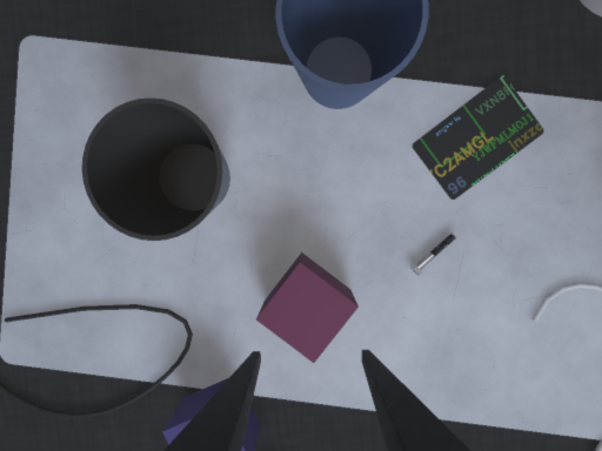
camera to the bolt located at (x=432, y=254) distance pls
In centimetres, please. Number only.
29.2
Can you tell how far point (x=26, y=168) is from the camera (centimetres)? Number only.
30.2
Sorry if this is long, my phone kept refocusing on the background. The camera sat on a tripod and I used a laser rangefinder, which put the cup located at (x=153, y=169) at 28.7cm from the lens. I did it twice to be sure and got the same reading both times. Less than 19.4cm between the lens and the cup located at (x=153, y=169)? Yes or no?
no
